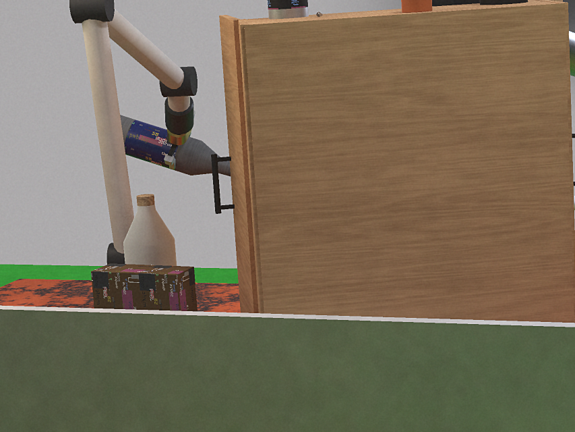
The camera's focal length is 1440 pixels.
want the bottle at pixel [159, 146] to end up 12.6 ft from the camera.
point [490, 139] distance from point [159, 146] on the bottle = 3.1 ft
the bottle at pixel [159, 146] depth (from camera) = 9.8 ft
